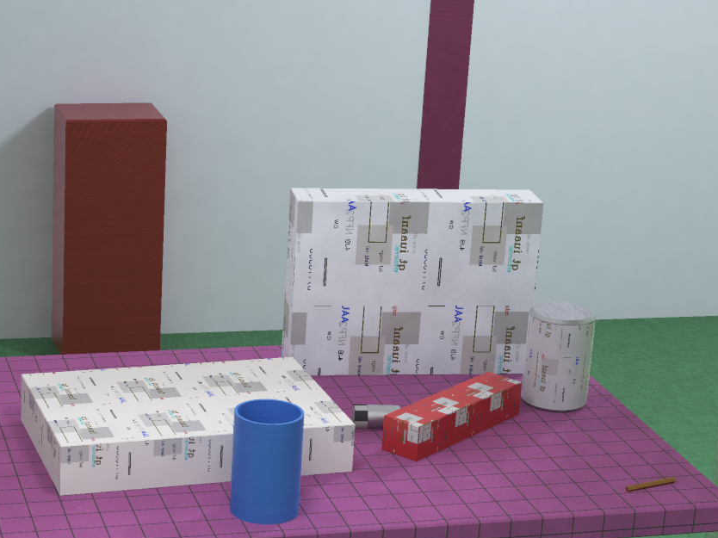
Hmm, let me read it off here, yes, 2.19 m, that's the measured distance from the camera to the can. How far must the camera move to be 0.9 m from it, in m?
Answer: 1.29
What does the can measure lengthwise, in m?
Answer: 0.12
